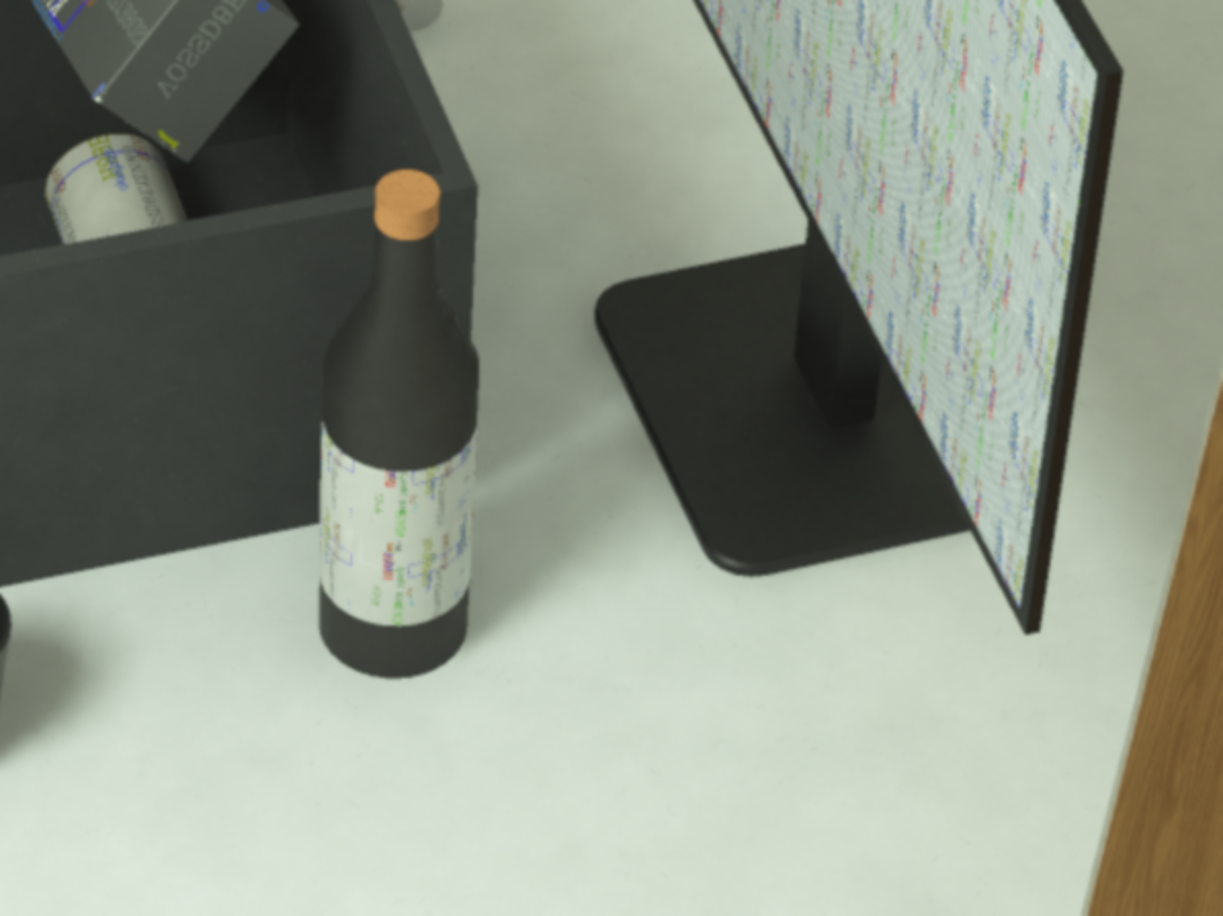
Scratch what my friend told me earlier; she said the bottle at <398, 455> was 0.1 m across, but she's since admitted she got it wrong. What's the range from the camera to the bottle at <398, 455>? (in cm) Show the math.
Actual span ≈ 7.5 cm
Edges: (322, 421), (475, 427)
Apparent span = √((475 - 322)² + (427 - 421)²) = 153 px
Focal length ≈ 5970 px
Depth = focal length × actual span / apparent span = 5970 × 7.5 / 153 = 292.6 cm
